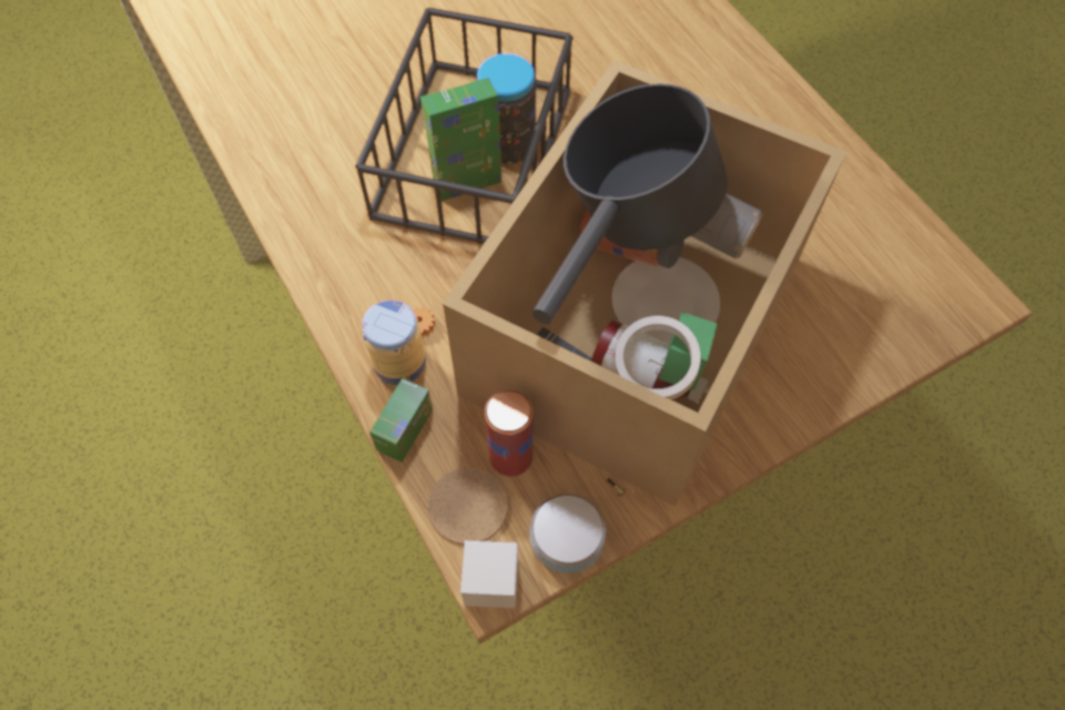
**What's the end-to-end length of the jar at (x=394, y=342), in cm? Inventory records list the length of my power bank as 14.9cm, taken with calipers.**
9.8cm

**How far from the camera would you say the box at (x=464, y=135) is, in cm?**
121.8cm

